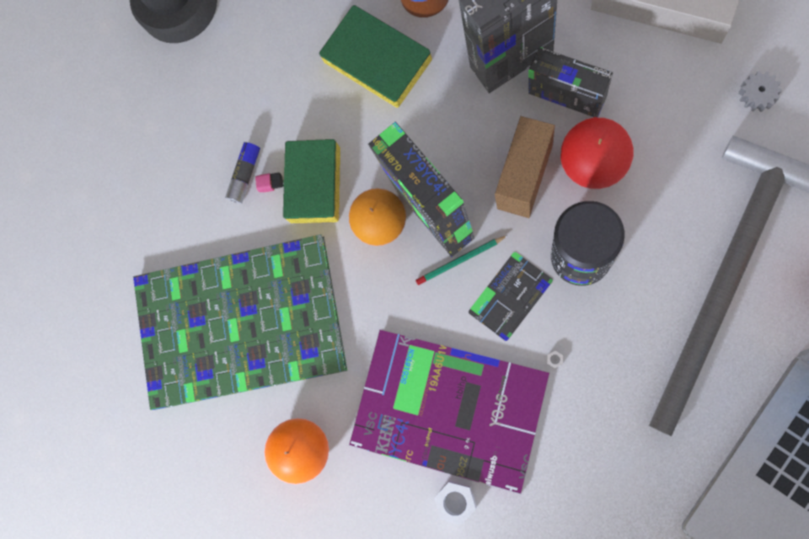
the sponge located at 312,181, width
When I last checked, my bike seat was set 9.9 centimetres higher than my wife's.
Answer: 6.3 centimetres.
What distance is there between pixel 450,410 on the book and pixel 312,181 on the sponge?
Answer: 29.8 centimetres.
